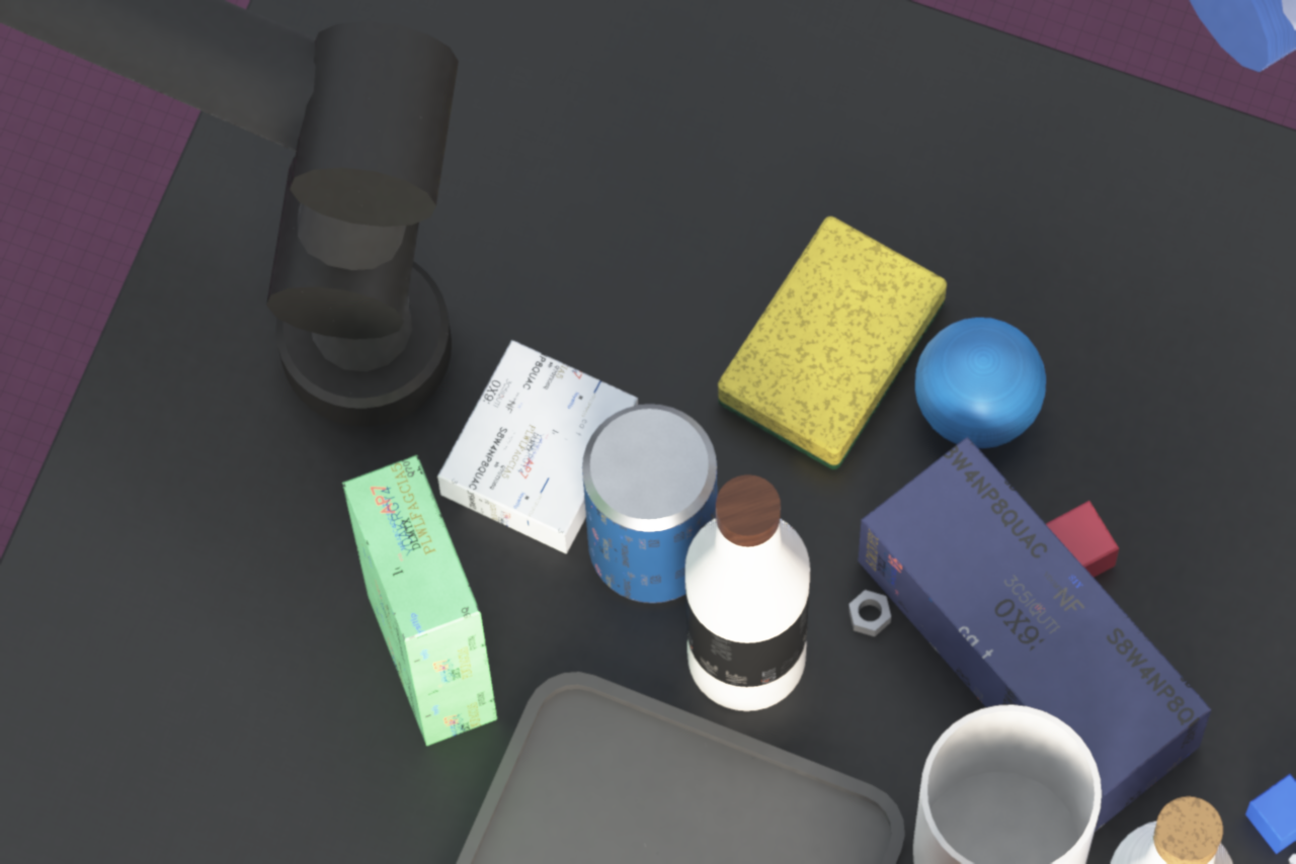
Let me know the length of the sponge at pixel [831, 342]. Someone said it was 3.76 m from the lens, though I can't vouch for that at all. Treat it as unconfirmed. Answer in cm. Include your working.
Distance ≈ 252.6 cm
Endpoints: (772, 434), (890, 250)
Size in the image = √((890 − 772)² + (434 − 250)²) = 219 px
Focal length ≈ 4900 px
True size = distance × size in the image ÷ focal length = 252.6 × 219 ÷ 4900 = 11.3 cm
